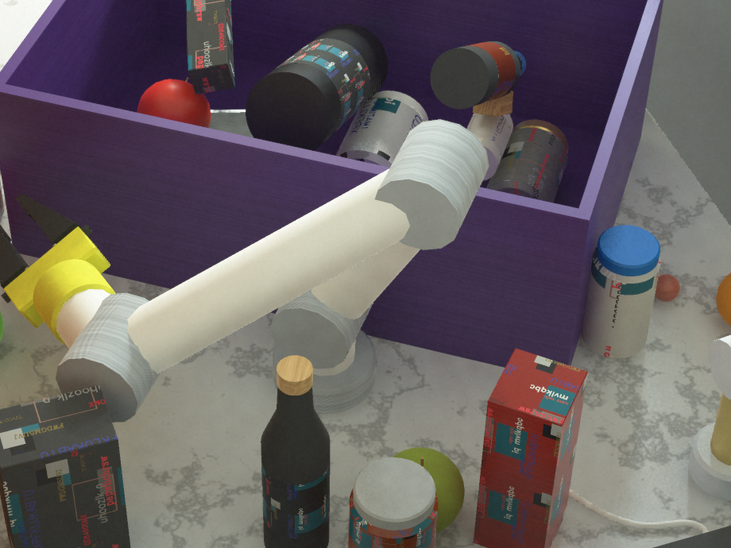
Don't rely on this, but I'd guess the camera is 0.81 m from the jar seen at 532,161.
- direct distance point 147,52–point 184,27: 0.05 m.
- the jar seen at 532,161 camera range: 1.94 m.
